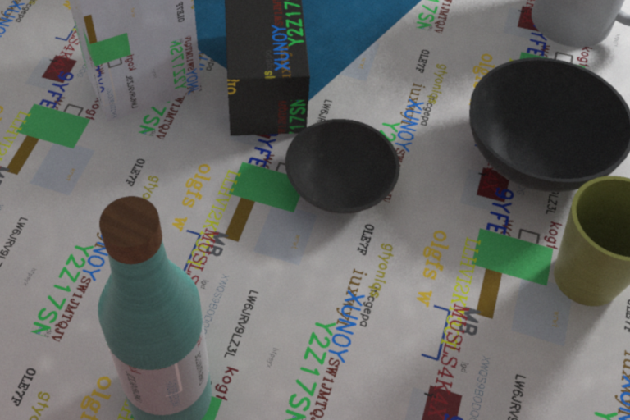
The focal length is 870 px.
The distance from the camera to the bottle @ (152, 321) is 47.9 cm.
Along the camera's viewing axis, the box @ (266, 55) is 70.7 cm out.
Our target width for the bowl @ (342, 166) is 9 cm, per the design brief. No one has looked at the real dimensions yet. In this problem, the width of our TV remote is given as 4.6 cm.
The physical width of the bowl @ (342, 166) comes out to 8.6 cm.
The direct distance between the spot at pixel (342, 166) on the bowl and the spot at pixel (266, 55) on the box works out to 11.2 cm.
